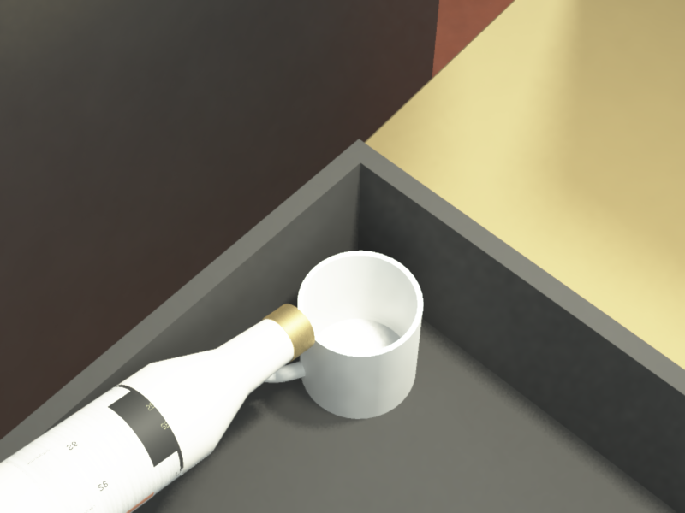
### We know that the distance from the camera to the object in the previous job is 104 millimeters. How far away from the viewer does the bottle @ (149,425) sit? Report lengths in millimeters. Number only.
670

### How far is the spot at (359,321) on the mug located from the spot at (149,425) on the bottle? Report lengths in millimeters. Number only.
225

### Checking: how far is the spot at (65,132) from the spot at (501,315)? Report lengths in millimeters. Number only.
358

